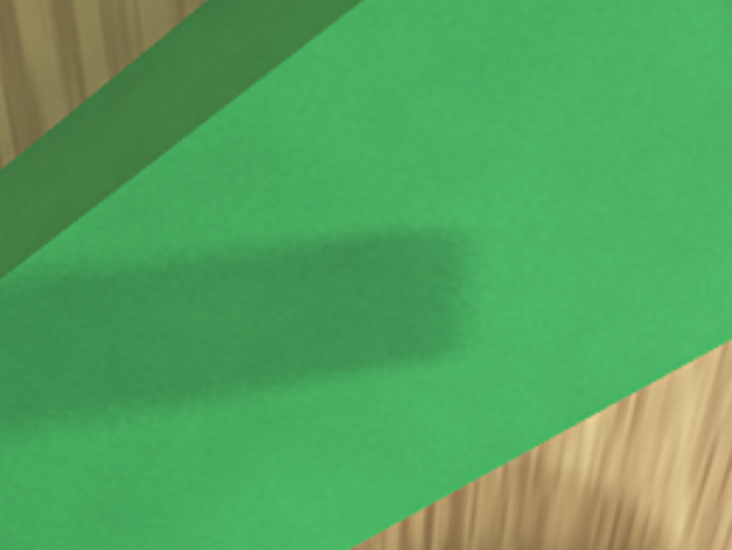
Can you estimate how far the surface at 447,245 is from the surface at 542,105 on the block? 0.02 m
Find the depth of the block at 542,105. 0.09 m
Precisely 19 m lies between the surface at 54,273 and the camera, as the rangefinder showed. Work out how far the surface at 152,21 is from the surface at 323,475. 0.07 m
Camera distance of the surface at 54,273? That 19 m doesn't fit this picture. I'd estimate 0.11 m.
